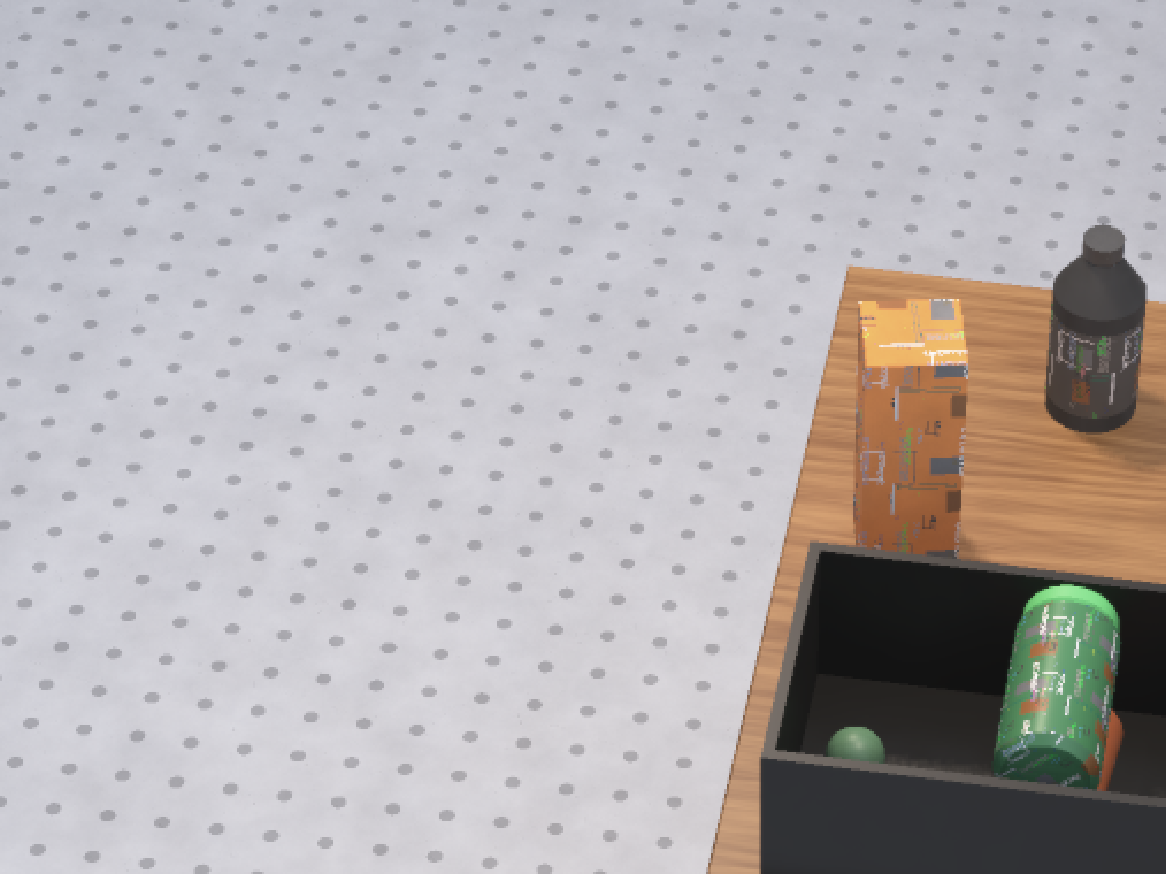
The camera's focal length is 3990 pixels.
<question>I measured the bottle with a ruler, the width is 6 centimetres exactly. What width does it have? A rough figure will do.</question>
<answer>The answer is 6 centimetres.</answer>
